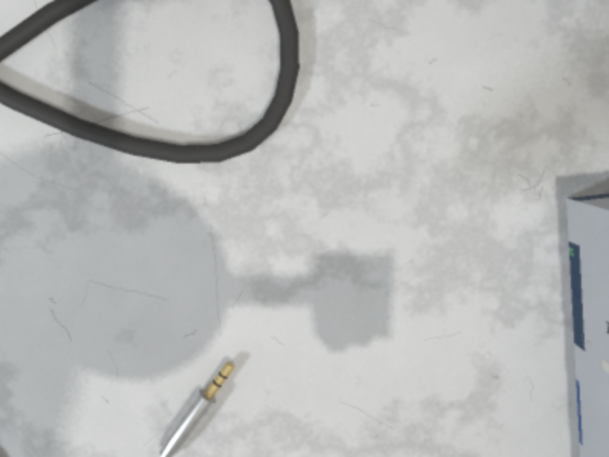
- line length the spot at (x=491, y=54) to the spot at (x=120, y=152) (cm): 12.3
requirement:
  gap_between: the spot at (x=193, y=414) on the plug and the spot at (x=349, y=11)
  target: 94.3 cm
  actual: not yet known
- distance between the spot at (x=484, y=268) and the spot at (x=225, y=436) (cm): 10.5
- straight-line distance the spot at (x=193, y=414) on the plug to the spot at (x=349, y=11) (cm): 14
